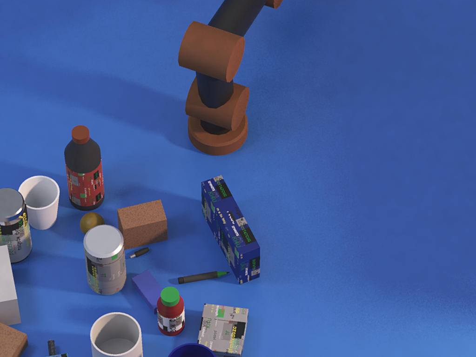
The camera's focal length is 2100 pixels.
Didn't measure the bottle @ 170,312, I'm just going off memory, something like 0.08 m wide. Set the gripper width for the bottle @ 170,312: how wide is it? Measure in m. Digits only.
0.04
